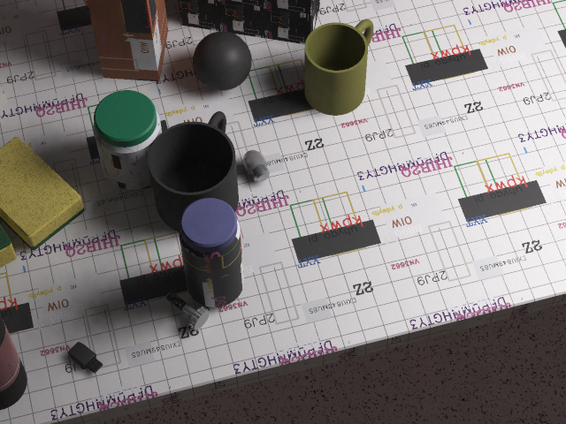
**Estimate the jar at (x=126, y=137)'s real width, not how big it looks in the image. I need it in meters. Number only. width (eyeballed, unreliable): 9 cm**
0.07

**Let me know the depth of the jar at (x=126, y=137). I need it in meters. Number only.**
1.37

